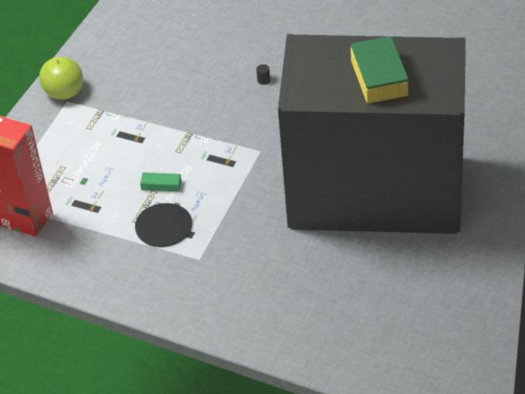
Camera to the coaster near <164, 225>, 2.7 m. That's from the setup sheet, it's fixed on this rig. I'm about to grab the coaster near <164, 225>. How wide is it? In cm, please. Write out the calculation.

Depth ≈ 270.0 cm (your figure)
Edges: (135, 225), (191, 225)
Size in pixels = 191 − 135 = 56 px
Focal length ≈ 1620 px
Actual size = depth × size in pixels ÷ focal length = 270.0 × 56 ÷ 1620 = 9.3 cm
